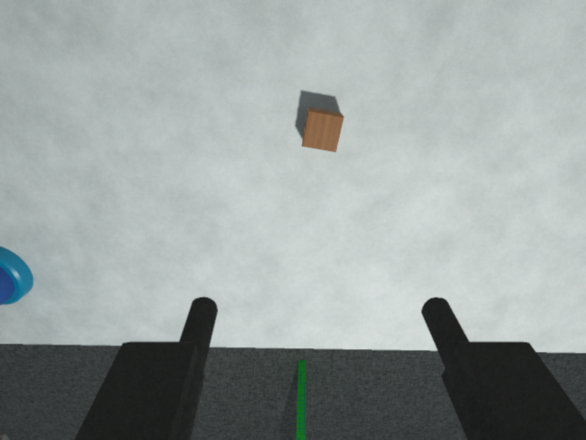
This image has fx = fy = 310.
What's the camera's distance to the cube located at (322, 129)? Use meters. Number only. 0.303
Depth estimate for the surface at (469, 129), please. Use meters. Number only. 0.331
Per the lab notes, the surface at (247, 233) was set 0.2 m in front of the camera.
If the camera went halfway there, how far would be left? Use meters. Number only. 0.1
